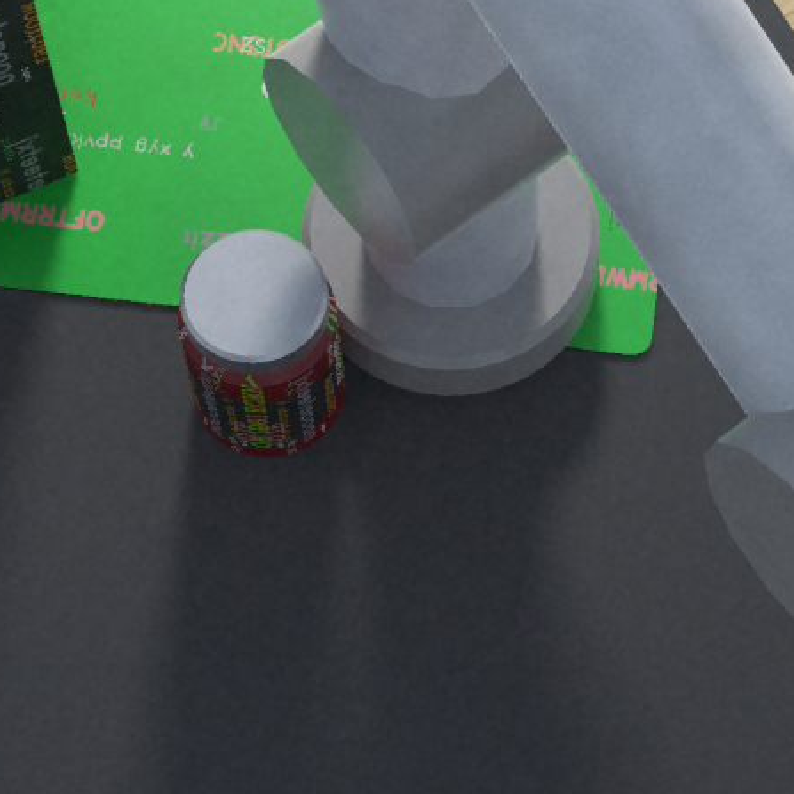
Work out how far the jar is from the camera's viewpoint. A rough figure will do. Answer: 130cm
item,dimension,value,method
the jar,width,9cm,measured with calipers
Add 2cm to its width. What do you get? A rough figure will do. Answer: 11cm
